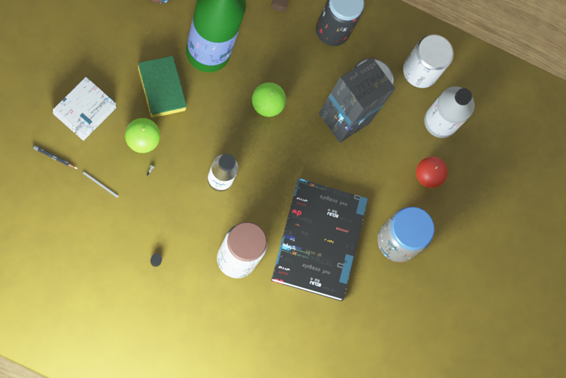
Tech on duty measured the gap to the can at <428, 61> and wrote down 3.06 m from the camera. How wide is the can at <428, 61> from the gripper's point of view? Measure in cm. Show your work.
Distance from the camera = 306.0 cm (your figure)
Endpoints: (412, 49), (443, 72)
Apparent size = √((443 - 412)² + (72 - 49)²) = 39 px
Focal length ≈ 1230 px
Physical size = distance from the camera · apparent size / focal length = 306.0 · 39 / 1230 = 9.7 cm
